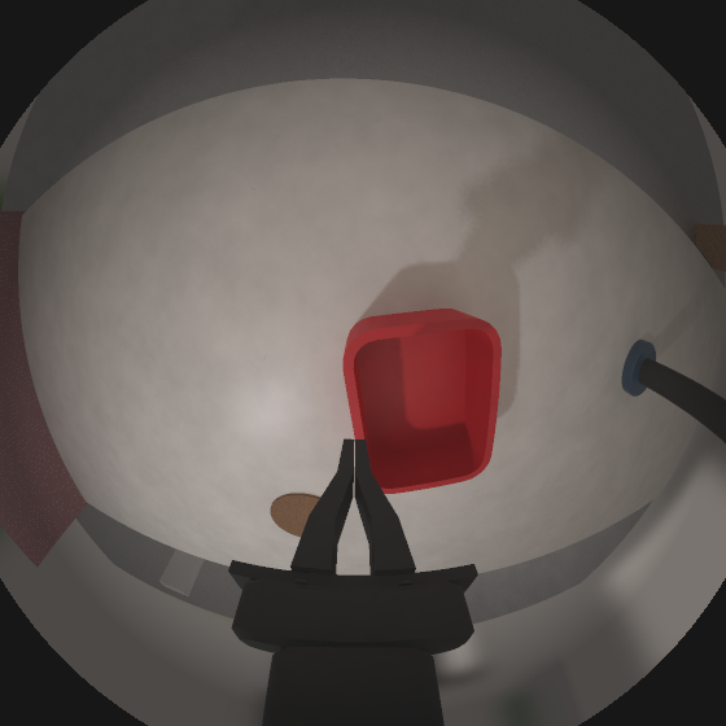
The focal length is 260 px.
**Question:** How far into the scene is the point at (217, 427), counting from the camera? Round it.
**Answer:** 27 centimeters from the camera.

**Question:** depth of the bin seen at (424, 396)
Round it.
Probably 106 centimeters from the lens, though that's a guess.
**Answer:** 26 centimeters or so.

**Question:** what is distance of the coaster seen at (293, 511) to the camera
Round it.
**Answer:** 31 centimeters from the camera.

